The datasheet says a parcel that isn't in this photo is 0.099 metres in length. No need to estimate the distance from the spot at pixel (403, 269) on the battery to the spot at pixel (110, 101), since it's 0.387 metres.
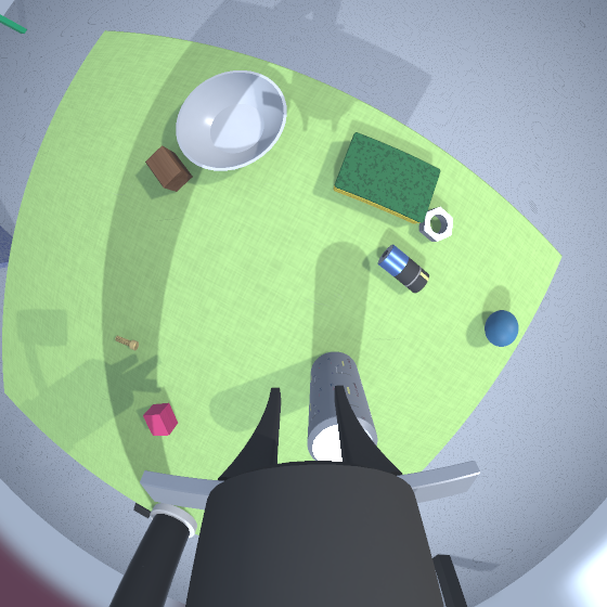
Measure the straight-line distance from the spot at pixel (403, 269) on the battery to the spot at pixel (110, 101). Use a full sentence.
In the real scene, the spot at pixel (403, 269) on the battery and the spot at pixel (110, 101) are separated by 0.387 metres, point to point.

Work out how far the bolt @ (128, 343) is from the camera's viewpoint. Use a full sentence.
The distance from the camera to the bolt @ (128, 343) is 0.291 metres.

